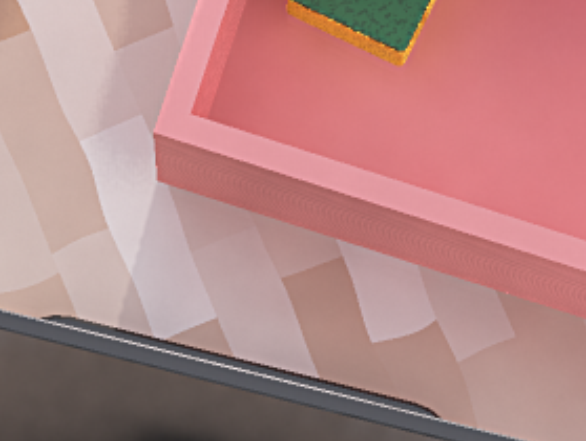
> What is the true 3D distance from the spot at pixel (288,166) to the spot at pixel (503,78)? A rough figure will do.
~17 centimetres
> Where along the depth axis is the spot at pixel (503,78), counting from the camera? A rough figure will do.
~283 centimetres
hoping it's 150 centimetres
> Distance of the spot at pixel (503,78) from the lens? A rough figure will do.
~283 centimetres
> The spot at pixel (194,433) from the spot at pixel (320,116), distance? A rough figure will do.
~41 centimetres
